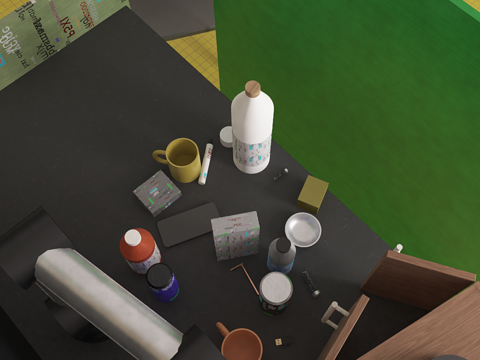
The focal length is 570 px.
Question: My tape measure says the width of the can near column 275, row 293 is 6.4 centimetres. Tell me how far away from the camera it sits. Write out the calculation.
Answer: Physical span ≈ 6.4 cm (given)
Opposite edges: (259, 289), (290, 297)
Span in the image = √((290 - 259)² + (297 - 289)²) = 32 px
Distance from the camera = focal length · physical span / span in the image = 570 · 6.4 / 32 = 114.0 cm
